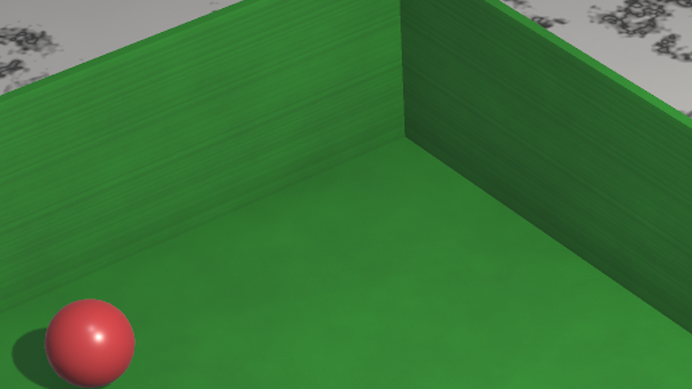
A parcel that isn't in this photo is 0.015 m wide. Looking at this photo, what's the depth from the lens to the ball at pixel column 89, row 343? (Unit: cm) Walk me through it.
Actual size: about 4.1 cm
Edge pixels: (45, 343), (133, 343)
Size in the image = 133 - 45 = 88 px
Focal length: about 2610 px
Depth = focal length * actual size / size in the image = 2610 * 4.1 / 88 = 121.6 cm
